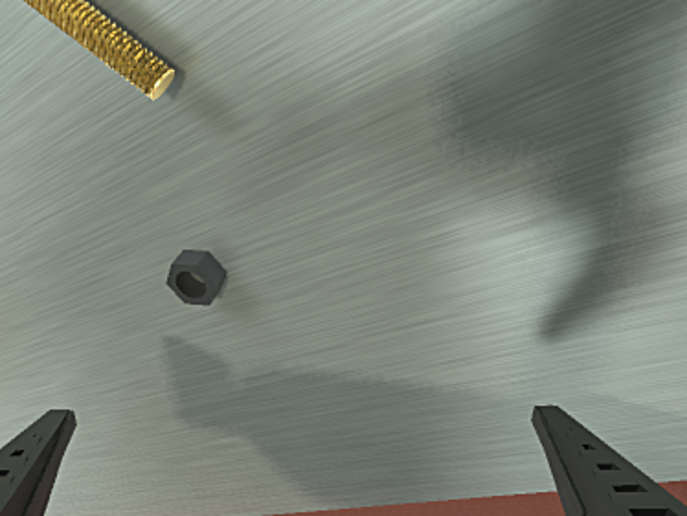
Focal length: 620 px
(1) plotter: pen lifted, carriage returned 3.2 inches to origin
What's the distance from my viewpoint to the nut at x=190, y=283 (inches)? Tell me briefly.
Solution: The z-distance from the camera to the nut at x=190, y=283 is 6.5 inches.
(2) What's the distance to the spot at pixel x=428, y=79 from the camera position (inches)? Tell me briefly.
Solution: The camera is separated from the spot at pixel x=428, y=79 by 4.7 inches.
